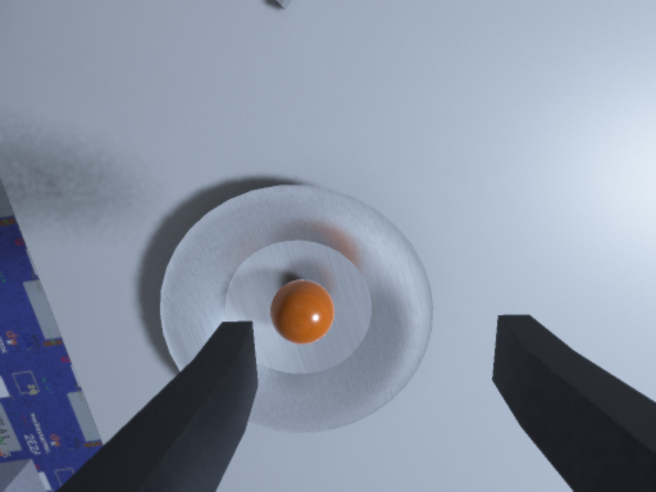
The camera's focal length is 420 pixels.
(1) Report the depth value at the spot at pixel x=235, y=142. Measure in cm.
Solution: Depth: 25.5cm.
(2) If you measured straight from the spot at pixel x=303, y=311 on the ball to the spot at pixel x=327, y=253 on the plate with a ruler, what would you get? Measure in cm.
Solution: Straight line: 4.7cm.
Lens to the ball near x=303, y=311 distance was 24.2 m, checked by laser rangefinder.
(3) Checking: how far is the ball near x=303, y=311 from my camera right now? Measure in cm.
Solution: About 24.2cm, going by the photo. Is 24.2 m a typo?
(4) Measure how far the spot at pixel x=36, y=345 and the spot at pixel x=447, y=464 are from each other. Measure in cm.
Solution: It comes to 138cm.
